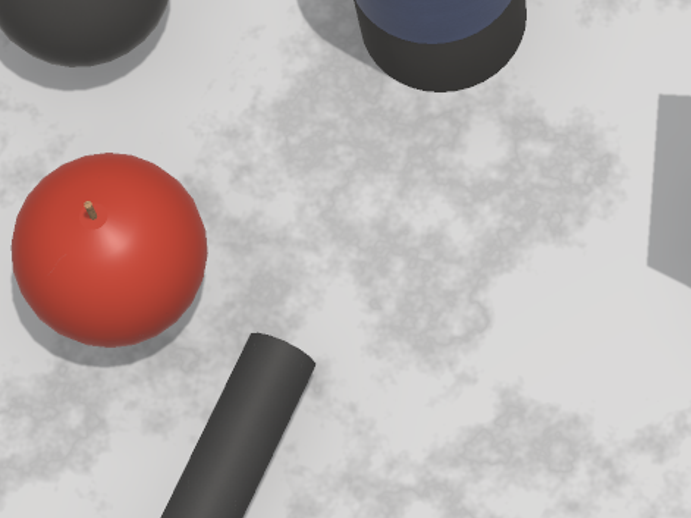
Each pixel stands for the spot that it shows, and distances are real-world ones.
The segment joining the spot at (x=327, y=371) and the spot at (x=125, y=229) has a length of 9 cm.
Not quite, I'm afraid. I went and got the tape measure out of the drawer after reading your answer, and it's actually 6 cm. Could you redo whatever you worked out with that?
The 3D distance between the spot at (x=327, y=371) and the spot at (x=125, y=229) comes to 6 cm.
